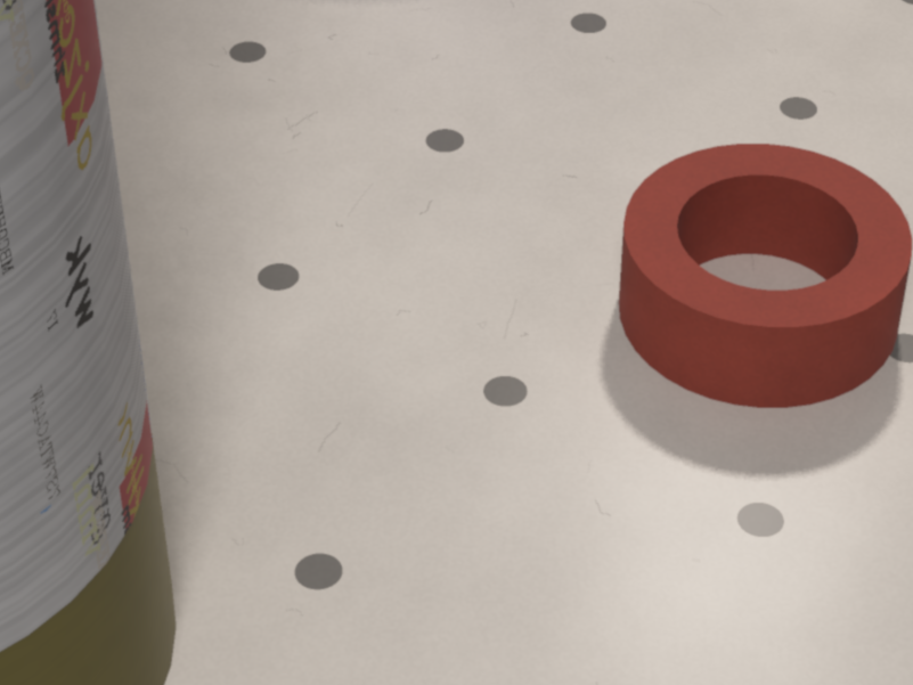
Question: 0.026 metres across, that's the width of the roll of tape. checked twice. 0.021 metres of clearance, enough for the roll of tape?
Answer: no

